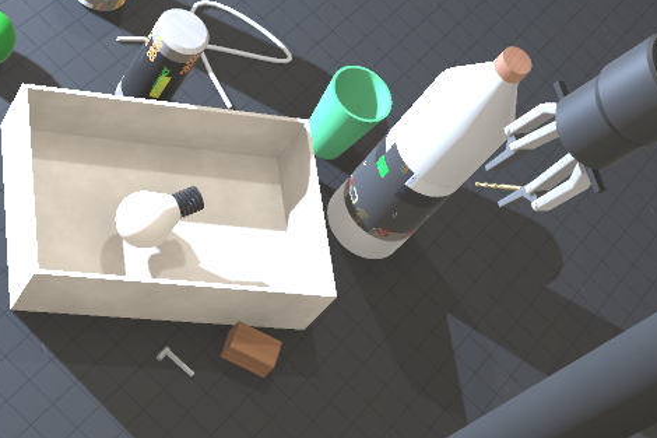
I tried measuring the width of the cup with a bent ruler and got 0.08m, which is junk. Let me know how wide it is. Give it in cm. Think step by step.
Distance from the camera ~ 167.4 cm
Edges: (326, 90), (362, 134)
Size in pixels = sqrt((362 - 326)**2 + (134 - 90)**2) = 57 px
Focal length ~ 1630 px
Physical size = distance from the camera * size in pixels / focal length = 167.4 * 57 / 1630 = 5.9 cm
